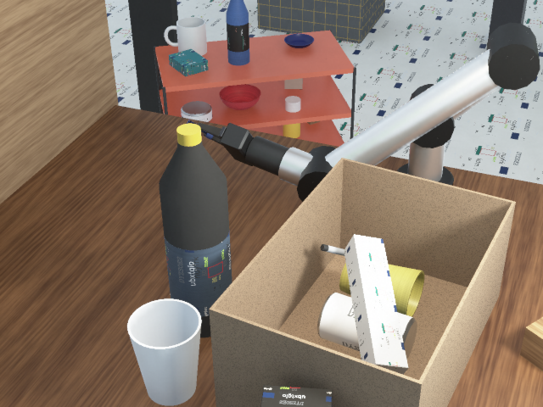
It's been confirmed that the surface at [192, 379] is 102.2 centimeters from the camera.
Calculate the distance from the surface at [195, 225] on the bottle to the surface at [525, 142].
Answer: I get 234.8 centimeters.
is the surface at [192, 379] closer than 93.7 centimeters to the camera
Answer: no
